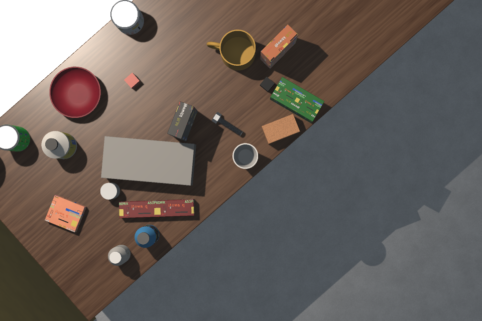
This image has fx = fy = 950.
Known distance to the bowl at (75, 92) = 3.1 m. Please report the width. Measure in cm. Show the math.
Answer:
Distance from the camera ~ 310.0 cm (as stated)
Endpoints: (49, 92), (100, 92)
Apparent size = 100 - 49 = 51 px
True size = distance from the camera * apparent size / focal length = 310.0 * 51 / 950 = 16.6 cm
